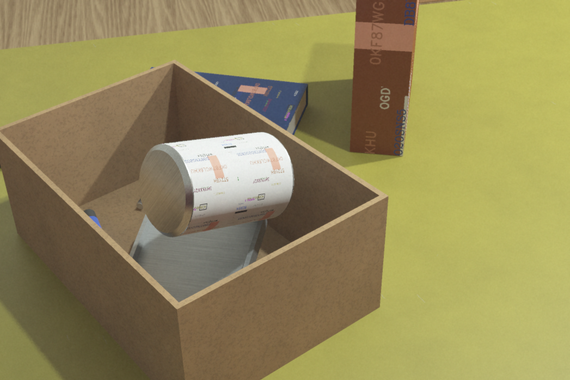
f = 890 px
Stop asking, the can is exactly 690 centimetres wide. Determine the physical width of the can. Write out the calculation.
690 centimetres can't be right, so I'll go by the picture.
Distance ≈ 70.7 cm
Endpoints: (208, 138), (225, 226)
Size in pixels = sqrt((225 - 208)^2 + (226 - 138)^2) = 90 px
Physical size = distance * size in pixels / focal length = 70.7 * 90 / 890 = 7.1 cm
